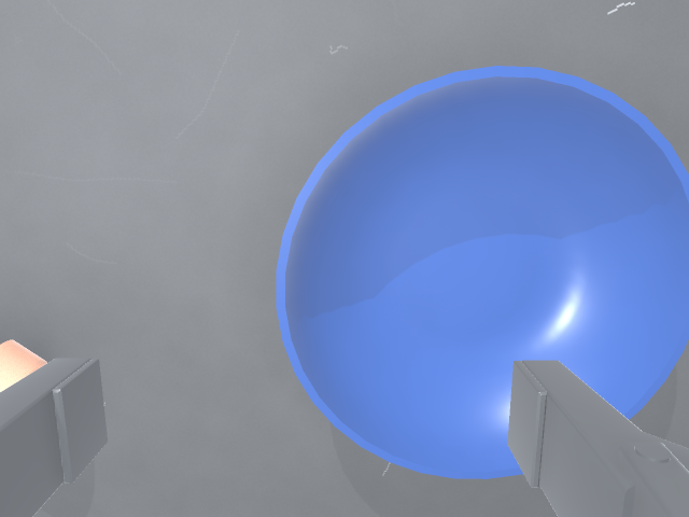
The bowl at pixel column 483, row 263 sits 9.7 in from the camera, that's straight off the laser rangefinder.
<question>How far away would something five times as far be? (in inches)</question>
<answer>48.5 in.</answer>
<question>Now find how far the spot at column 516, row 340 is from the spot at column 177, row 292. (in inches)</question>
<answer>Around 7 in.</answer>
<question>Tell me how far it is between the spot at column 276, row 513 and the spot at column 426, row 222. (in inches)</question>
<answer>Around 7.5 in.</answer>
